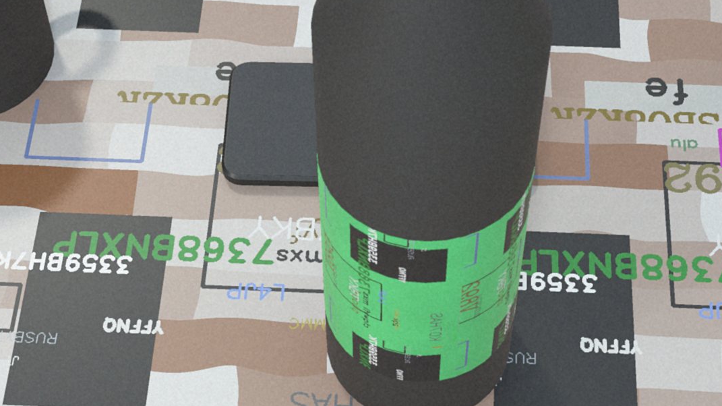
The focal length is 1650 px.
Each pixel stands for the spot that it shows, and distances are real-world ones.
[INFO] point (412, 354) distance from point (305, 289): 10.9 cm.
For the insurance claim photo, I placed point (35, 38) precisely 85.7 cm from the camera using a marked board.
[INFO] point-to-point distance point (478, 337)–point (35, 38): 29.8 cm.
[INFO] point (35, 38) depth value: 85.7 cm.
